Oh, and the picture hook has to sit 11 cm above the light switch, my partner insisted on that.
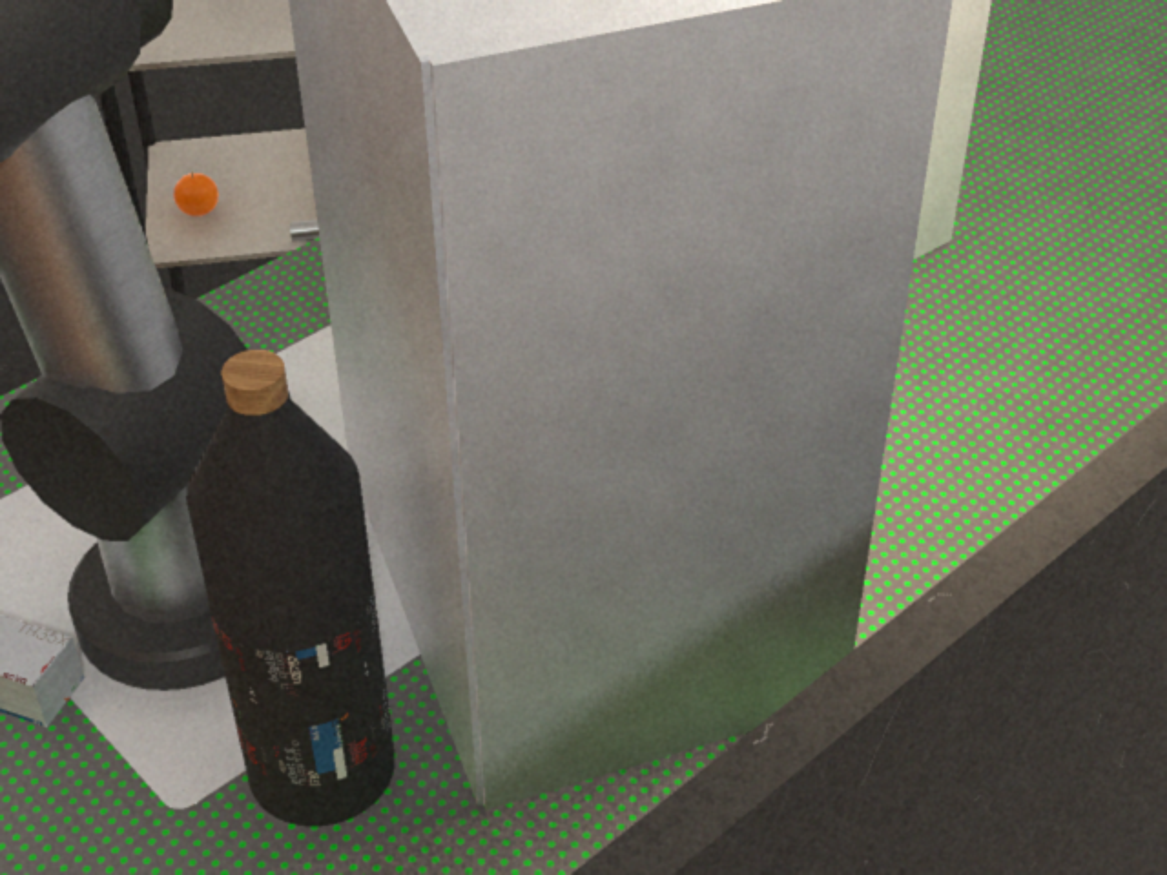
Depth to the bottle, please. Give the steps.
Physical span ≈ 8.4 cm
Edge pixels: (210, 603), (371, 571)
Span in the image = sqrt((371 - 210)^2 + (603 - 571)^2) = 164 px
Focal length ≈ 1750 px
Depth = focal length * physical span / span in the image = 1750 * 8.4 / 164 = 89.6 cm
